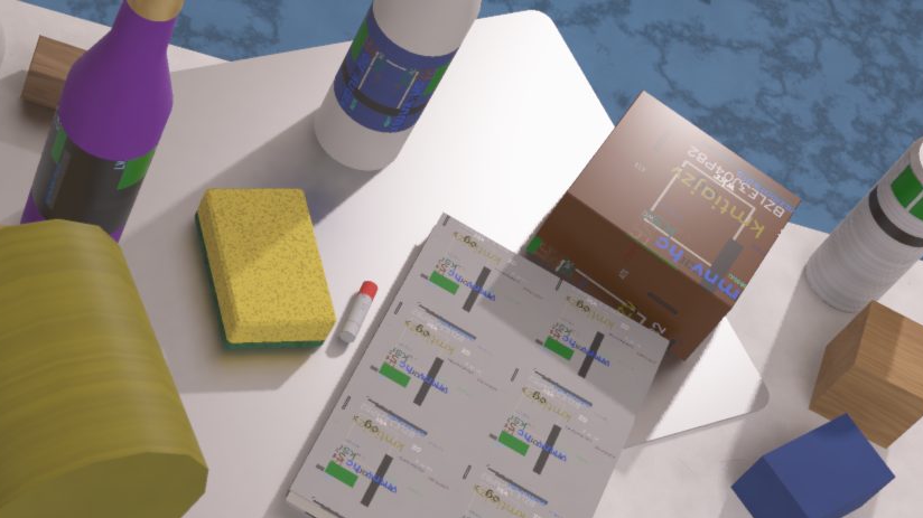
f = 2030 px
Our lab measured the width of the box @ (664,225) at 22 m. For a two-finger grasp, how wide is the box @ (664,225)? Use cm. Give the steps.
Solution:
22 m can't be right, so I'll go by the picture.
Depth ≈ 126.6 cm
Endpoints: (583, 168), (747, 283)
Span in pixels = sqrt((747 - 583)^2 + (283 - 168)^2) = 200 px
True span = depth * span in pixels / focal length = 126.6 * 200 / 2030 = 12.5 cm
